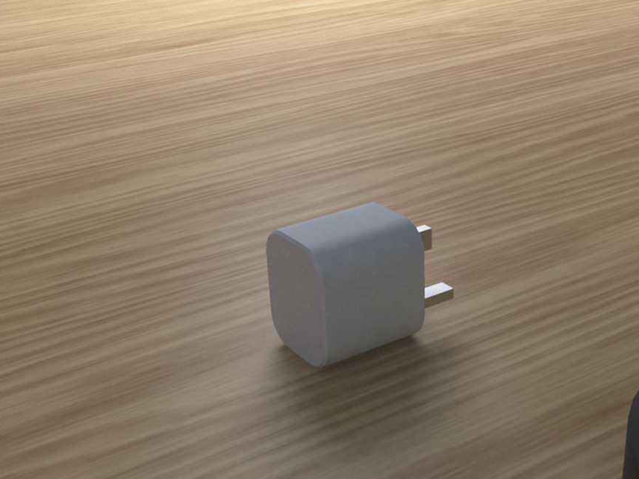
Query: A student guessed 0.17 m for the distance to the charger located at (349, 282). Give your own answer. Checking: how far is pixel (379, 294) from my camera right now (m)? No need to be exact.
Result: I'd estimate 0.31 m.
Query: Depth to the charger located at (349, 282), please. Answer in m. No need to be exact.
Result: I'd say 0.3 m.
